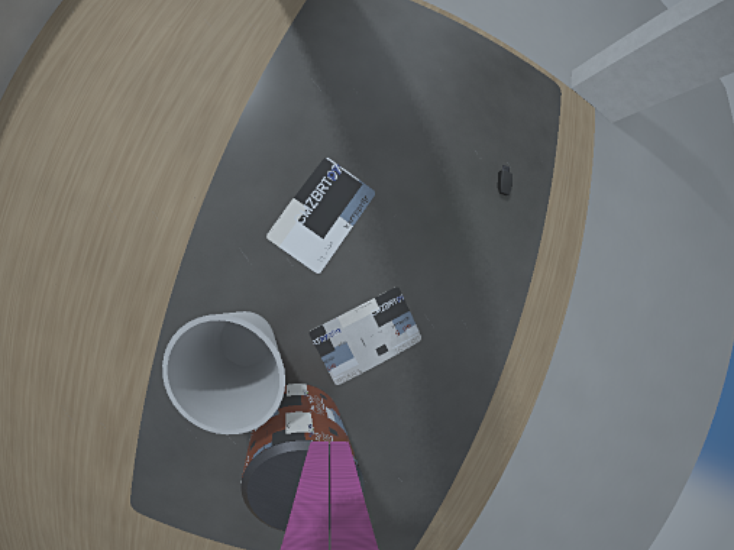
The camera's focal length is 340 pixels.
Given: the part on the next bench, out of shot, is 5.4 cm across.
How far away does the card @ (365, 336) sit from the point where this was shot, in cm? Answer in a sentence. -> The card @ (365, 336) sits 28.6 cm from the camera.
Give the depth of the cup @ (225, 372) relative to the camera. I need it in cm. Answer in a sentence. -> The cup @ (225, 372) has a depth from the camera of 23.4 cm.
